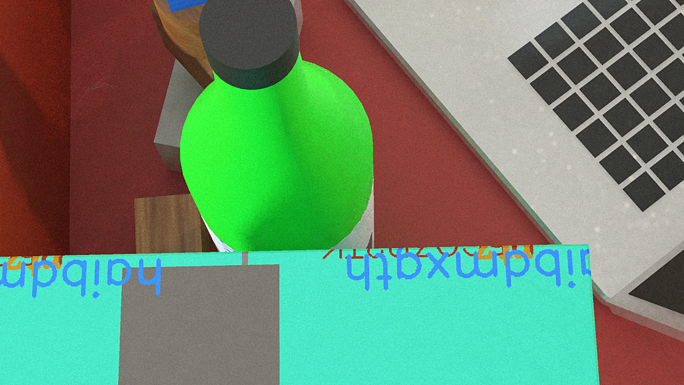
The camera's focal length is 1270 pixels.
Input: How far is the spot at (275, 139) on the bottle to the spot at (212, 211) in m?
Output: 0.057 m.
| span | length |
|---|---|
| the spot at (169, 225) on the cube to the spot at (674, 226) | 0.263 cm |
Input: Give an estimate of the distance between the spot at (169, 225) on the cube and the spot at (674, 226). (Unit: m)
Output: That 0.263 cm doesn't fit this picture. I'd estimate 0.263 m.
